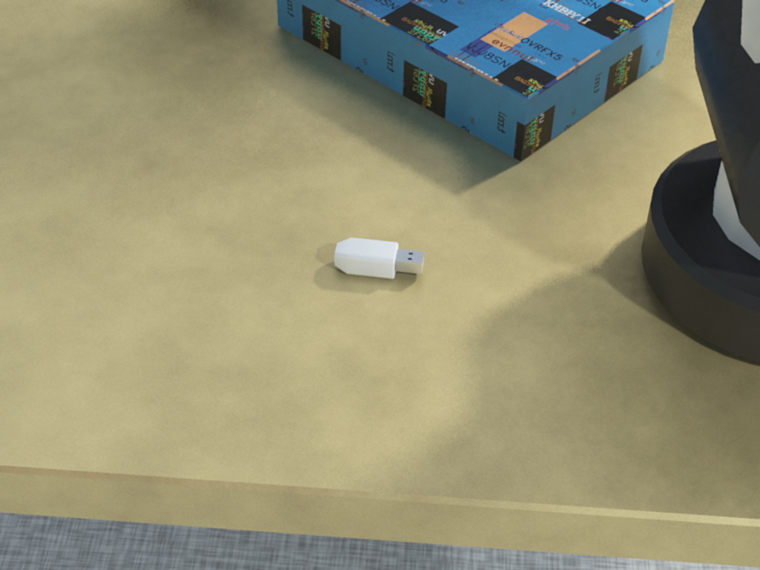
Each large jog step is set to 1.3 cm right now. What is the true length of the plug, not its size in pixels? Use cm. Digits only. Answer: 4
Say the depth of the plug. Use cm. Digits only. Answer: 60
